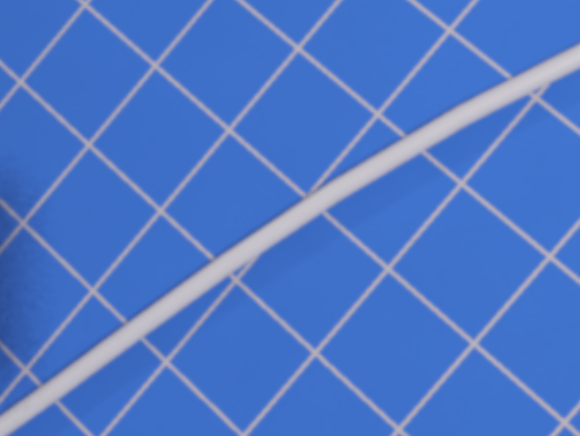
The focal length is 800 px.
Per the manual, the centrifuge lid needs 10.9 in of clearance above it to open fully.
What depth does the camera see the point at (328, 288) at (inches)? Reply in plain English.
I'd estimate 5.4 in.
